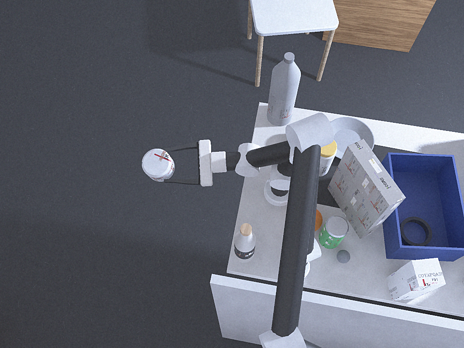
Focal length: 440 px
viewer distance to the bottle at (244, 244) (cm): 116.8
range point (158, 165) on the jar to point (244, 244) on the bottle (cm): 36.2
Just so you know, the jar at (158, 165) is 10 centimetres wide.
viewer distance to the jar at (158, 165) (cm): 125
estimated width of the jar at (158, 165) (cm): 10
